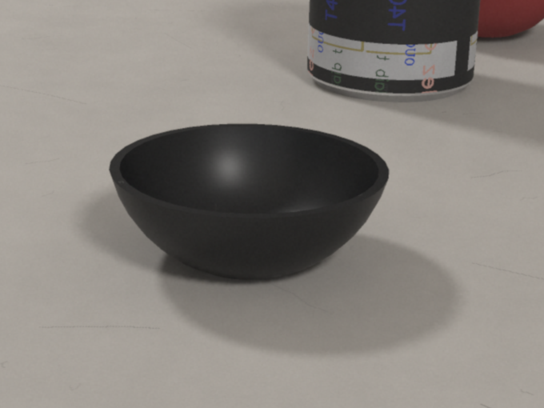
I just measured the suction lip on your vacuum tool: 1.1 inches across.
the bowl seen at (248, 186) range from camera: 15.3 inches
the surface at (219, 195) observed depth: 15.2 inches
